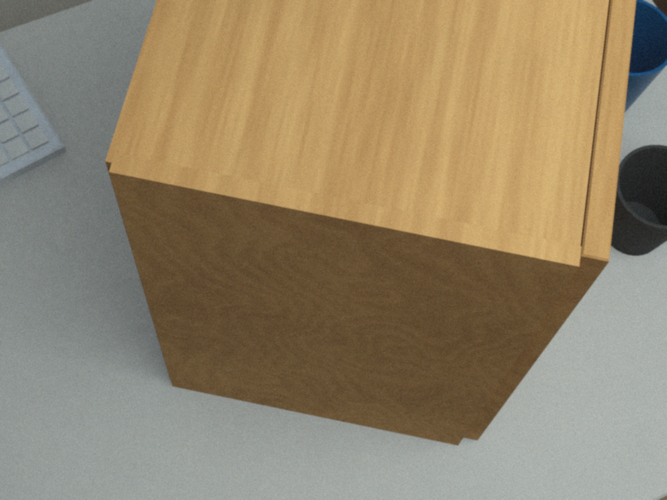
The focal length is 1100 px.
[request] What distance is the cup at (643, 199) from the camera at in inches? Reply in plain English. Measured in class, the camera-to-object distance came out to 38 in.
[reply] The camera is 38 in from the cup at (643, 199).
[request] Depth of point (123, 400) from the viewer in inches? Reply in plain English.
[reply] 34.7 in from the camera.
